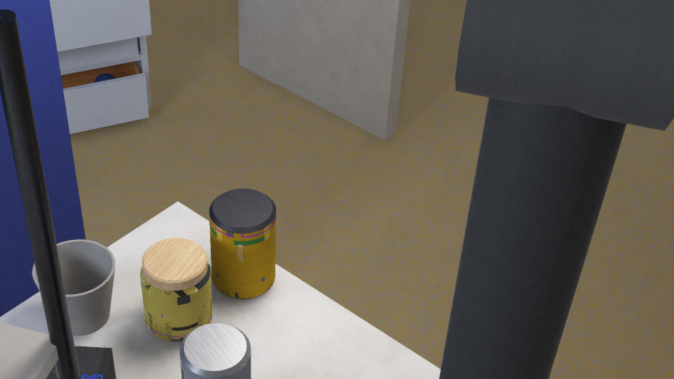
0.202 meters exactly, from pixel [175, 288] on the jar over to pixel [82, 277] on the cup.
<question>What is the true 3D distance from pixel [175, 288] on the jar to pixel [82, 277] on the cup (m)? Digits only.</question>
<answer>0.202</answer>
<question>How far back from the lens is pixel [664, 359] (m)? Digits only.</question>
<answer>2.841</answer>
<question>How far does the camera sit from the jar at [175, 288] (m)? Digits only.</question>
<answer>1.401</answer>
